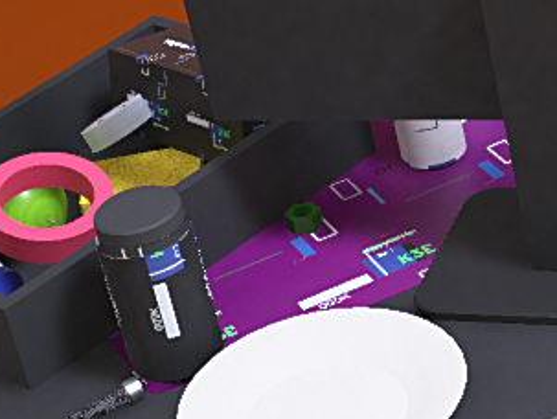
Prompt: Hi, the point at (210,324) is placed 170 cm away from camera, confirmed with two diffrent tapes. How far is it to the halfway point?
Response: 85 cm

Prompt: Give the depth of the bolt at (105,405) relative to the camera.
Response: around 168 cm

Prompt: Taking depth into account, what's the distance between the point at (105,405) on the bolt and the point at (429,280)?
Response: around 26 cm

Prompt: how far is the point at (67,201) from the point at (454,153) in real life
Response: around 31 cm

